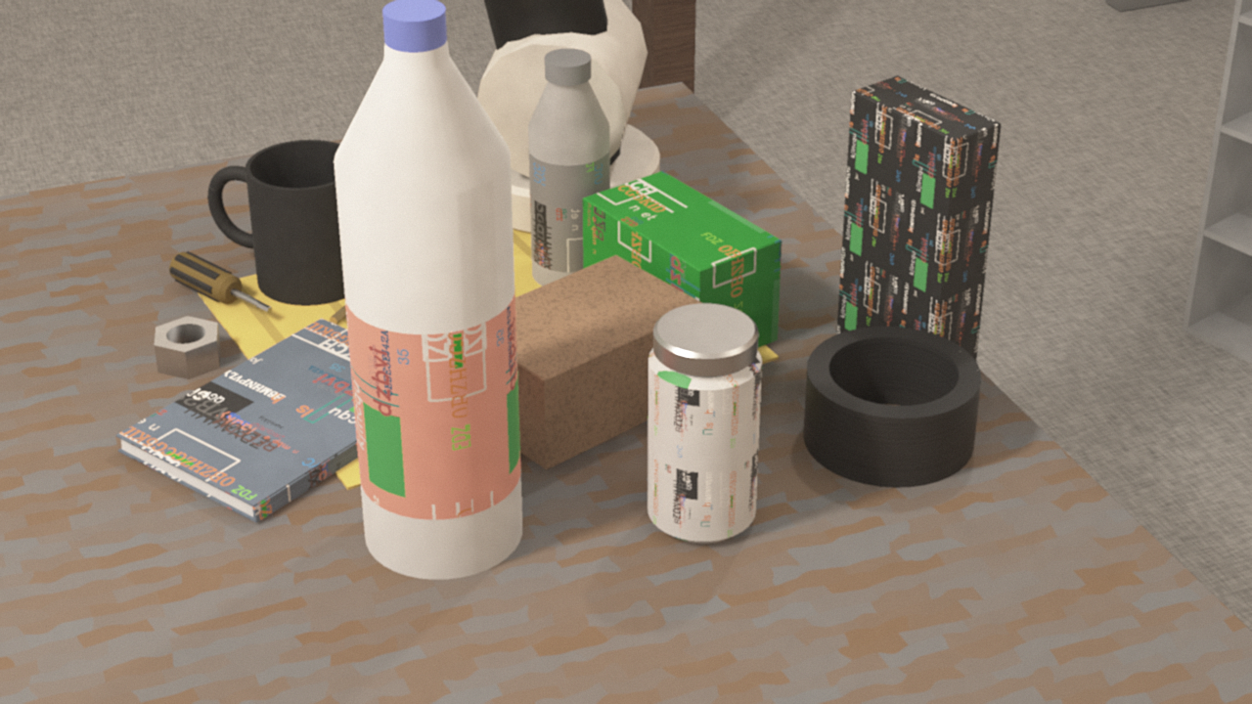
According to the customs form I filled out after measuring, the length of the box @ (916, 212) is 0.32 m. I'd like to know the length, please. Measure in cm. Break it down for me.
True size = 32.0 cm (your figure)
There's nothing to calculate: the length is 32.0 cm.
